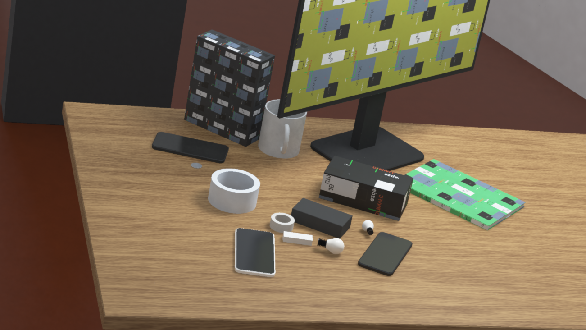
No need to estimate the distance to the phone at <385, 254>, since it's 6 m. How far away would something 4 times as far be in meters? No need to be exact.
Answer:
24 m
